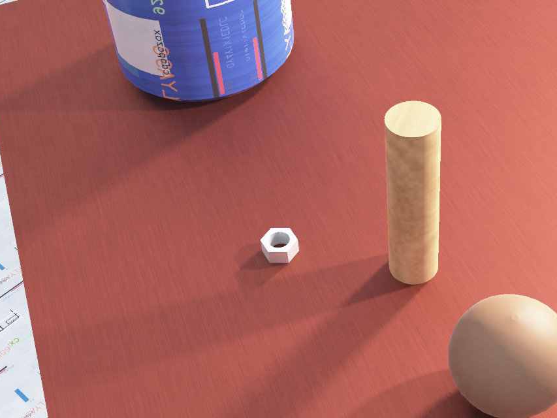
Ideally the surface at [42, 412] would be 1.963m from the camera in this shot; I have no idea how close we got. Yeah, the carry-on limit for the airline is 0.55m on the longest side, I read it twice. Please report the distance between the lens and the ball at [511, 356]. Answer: Around 0.3m
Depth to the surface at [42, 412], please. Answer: Around 2.074m
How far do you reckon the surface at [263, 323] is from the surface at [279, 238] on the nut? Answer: Around 0.041m
